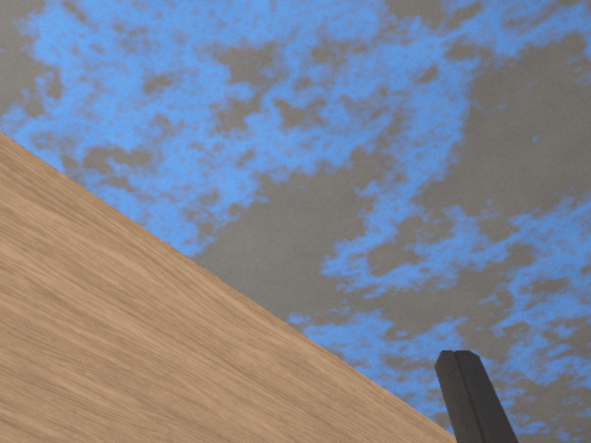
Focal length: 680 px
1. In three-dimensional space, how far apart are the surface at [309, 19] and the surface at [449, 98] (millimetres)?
89 mm
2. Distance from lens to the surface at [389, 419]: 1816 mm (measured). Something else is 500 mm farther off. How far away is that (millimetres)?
2316 mm
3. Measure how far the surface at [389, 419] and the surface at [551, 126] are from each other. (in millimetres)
1550 mm
